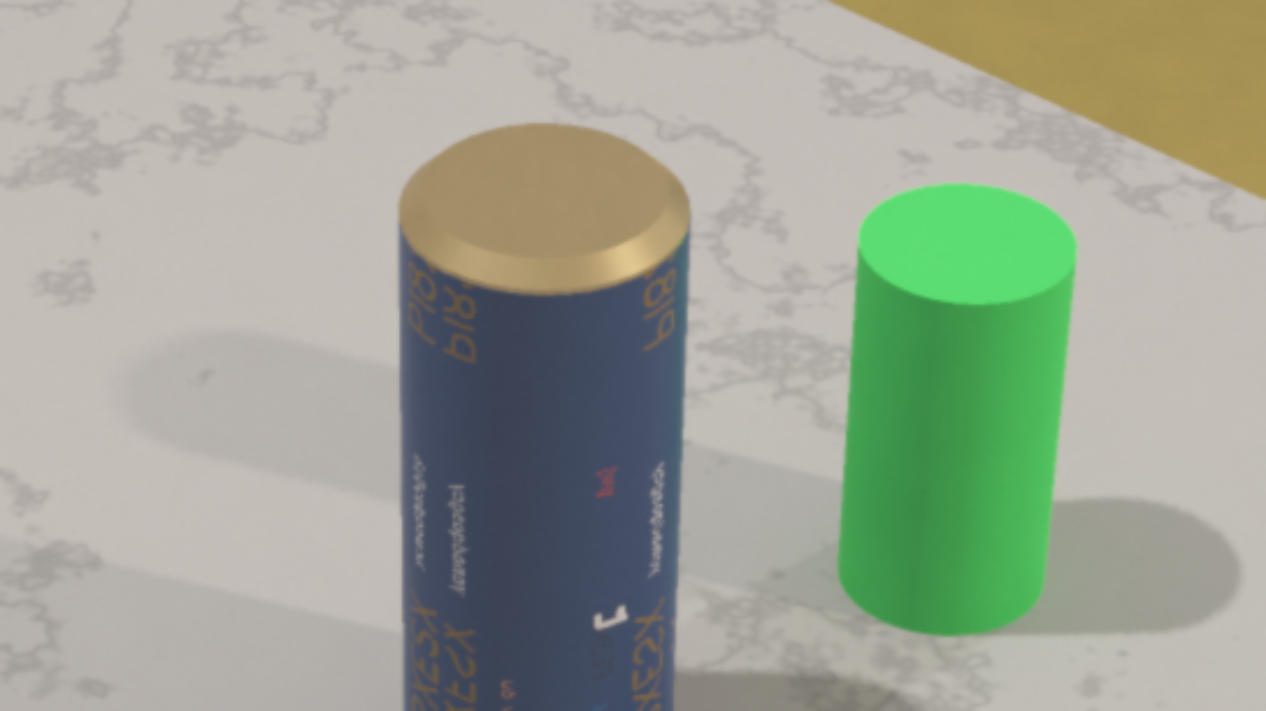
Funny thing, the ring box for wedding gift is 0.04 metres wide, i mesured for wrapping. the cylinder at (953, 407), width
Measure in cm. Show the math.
Distance from the camera ≈ 87.1 cm
Edge pixels: (849, 402), (1060, 417)
Size in the image = √((1060 − 849)² + (417 − 402)²) = 212 px
Focal length ≈ 4340 px
Physical size = distance from the camera × size in the image / focal length = 87.1 × 212 / 4340 = 4.3 cm
